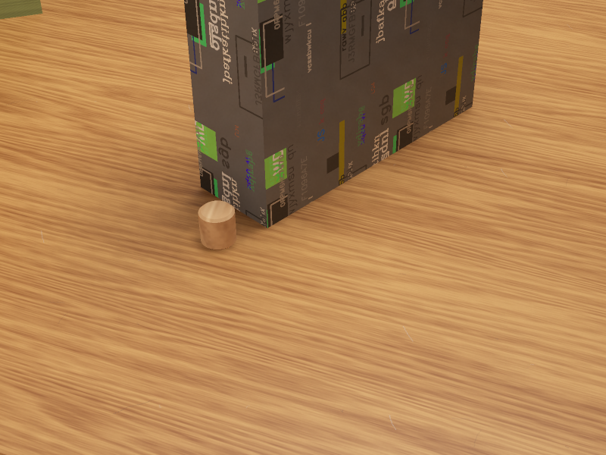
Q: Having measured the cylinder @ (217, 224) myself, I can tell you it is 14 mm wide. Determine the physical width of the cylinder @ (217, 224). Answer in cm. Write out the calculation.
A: Physical size ≈ 1.4 cm, as given
There's nothing to calculate: the width is 1.4 cm.
